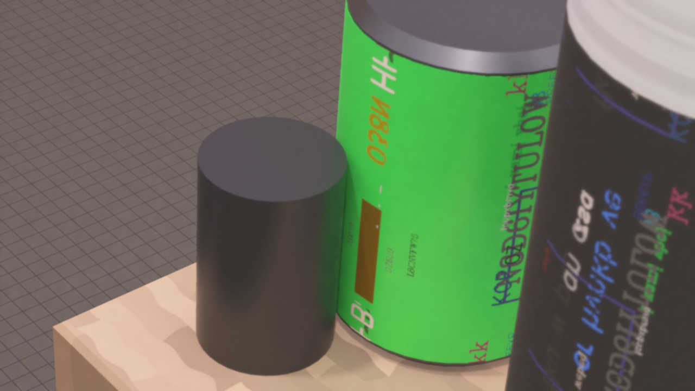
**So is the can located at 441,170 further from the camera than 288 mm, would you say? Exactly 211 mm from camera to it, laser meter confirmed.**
Nope.

